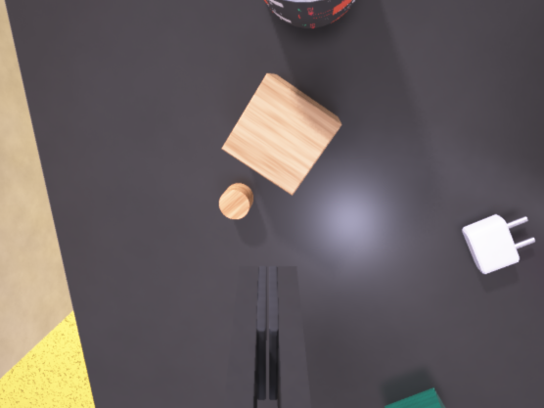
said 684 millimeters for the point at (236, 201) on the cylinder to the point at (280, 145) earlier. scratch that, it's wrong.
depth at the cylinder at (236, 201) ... 316 millimeters
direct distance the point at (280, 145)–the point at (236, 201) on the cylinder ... 72 millimeters
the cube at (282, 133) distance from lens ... 261 millimeters
